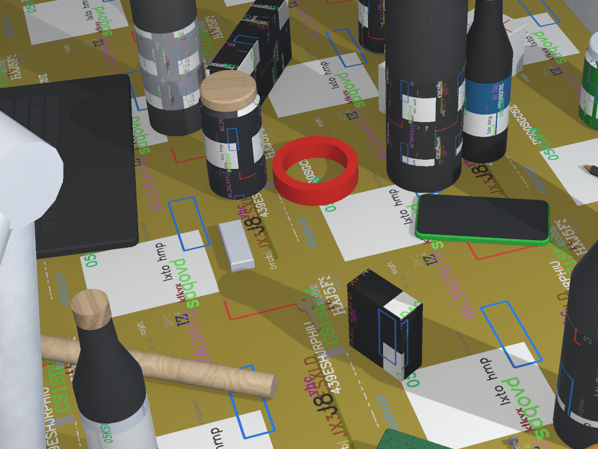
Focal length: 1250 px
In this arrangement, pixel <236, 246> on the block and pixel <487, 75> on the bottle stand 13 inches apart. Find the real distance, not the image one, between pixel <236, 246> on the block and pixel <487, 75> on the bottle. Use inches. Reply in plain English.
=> It comes to 13 inches.
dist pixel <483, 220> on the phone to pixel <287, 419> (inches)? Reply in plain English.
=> 13.2 inches
